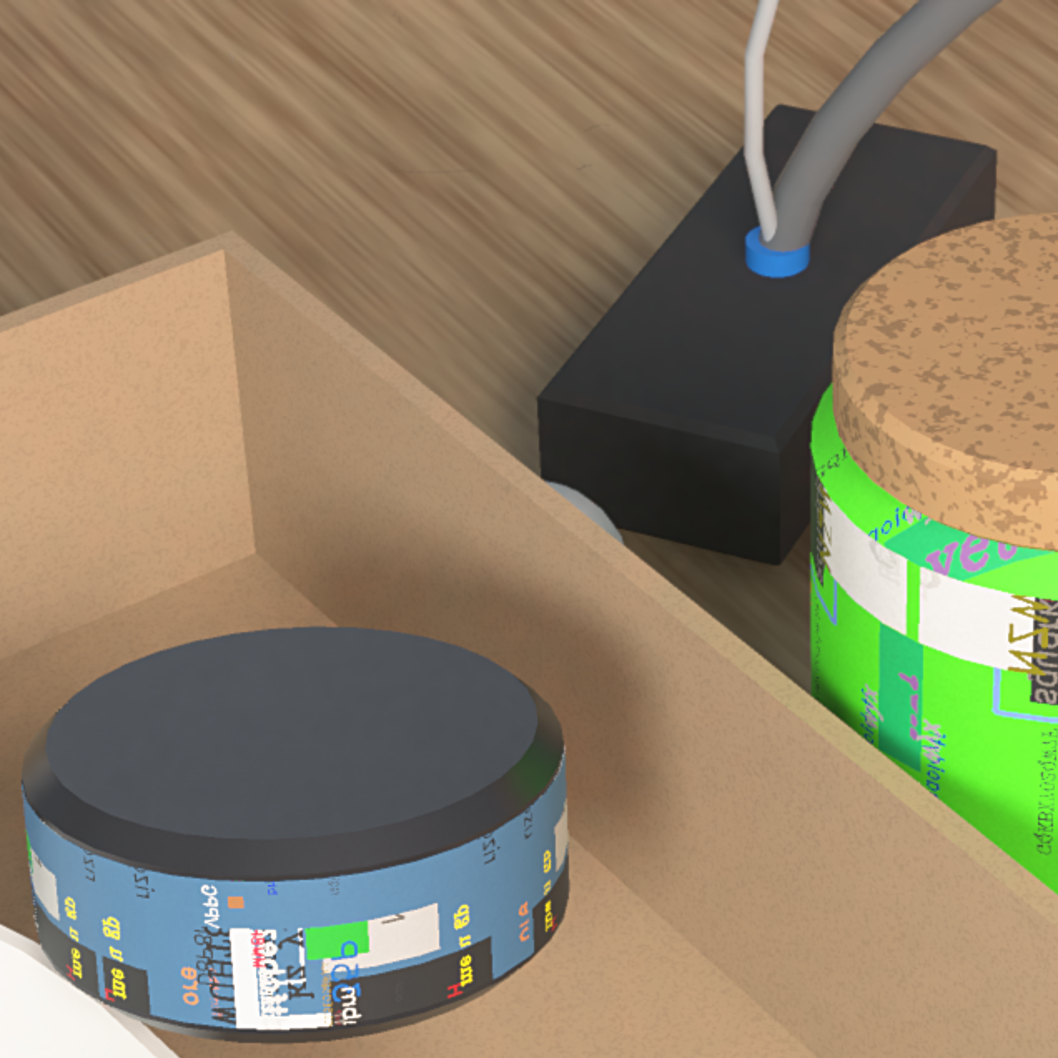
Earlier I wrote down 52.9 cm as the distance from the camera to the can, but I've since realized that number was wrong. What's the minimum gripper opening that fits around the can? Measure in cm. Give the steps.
Distance from the camera ≈ 61.1 cm
Opposite edges: (29, 851), (565, 818)
Apparent span = √((565 - 29)² + (851 - 818)²) = 537 px
Focal length ≈ 3950 px
True span = distance from the camera × apparent span / focal length = 61.1 × 537 / 3950 = 8.3 cm
